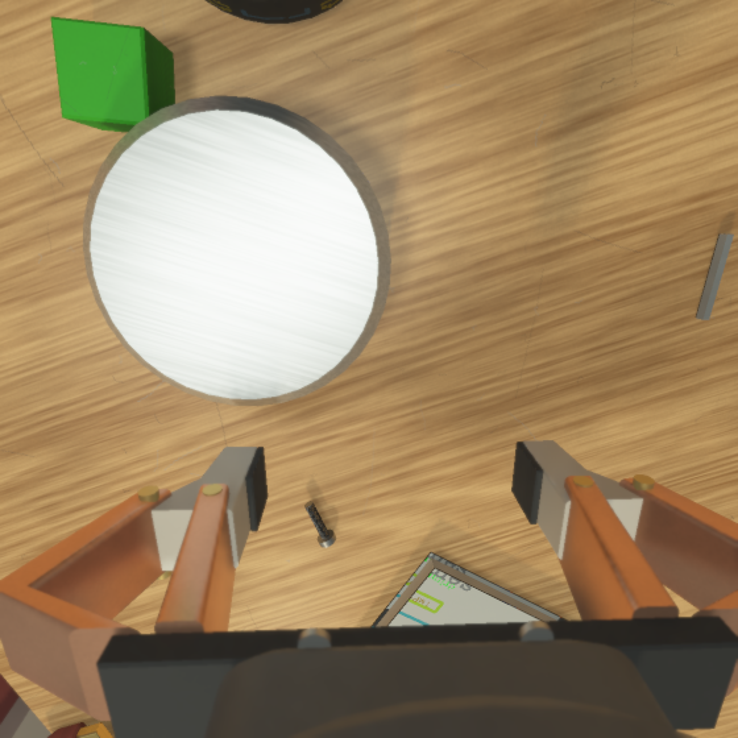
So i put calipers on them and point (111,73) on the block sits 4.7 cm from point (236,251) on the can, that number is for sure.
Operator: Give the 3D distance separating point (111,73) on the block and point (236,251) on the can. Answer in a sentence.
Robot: I get 4.7 cm.
